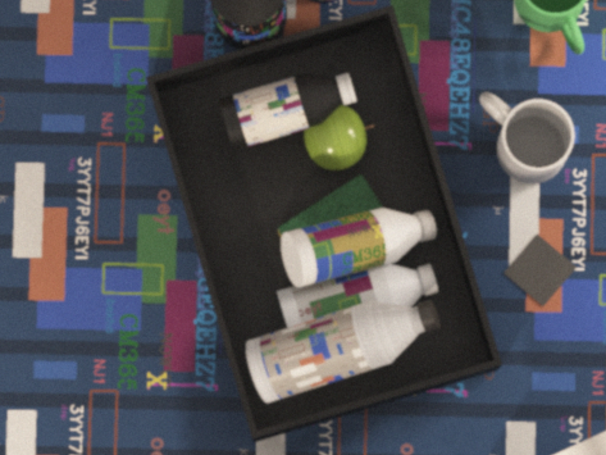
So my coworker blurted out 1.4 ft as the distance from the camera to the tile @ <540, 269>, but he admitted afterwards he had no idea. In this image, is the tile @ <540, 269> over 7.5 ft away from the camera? Yes
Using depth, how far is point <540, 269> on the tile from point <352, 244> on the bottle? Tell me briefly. I'd say 0.7 ft.
